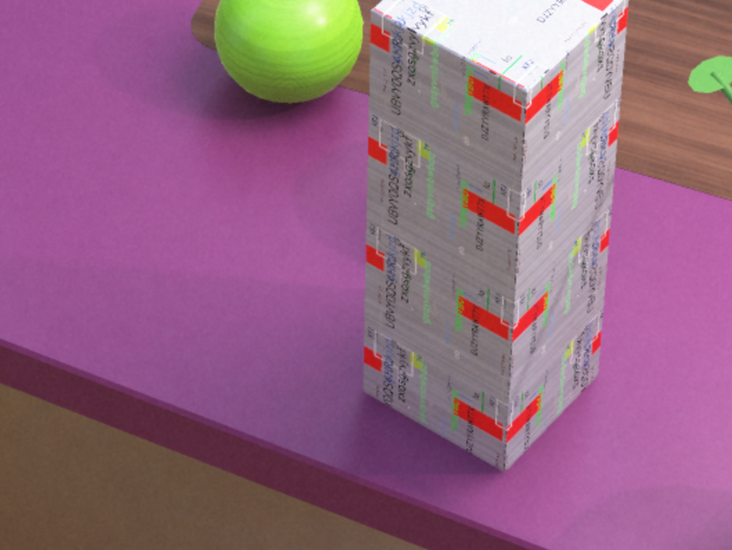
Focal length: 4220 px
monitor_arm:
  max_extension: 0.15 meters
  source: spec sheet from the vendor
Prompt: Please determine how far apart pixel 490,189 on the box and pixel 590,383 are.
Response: 0.17 meters.

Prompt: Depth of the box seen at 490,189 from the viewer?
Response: 1.67 meters.

